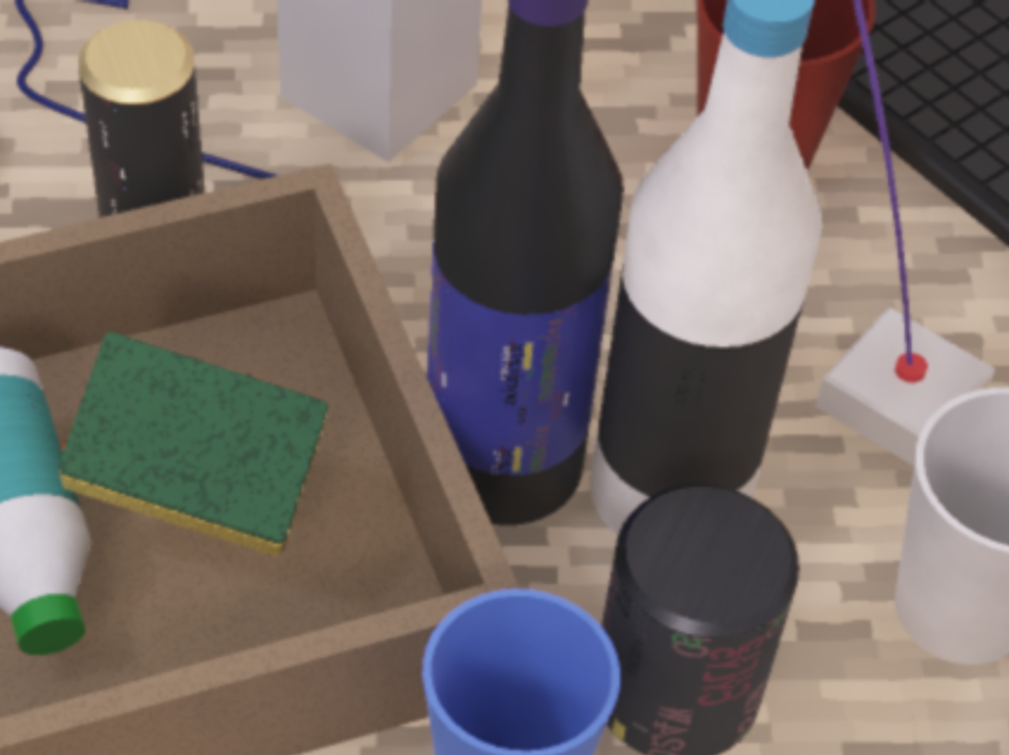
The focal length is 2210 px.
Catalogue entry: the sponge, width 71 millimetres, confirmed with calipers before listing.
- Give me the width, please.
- 71 millimetres wide.
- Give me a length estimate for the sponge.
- 102 millimetres.
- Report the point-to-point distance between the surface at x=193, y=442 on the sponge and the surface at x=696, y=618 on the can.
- Straight line: 232 millimetres.
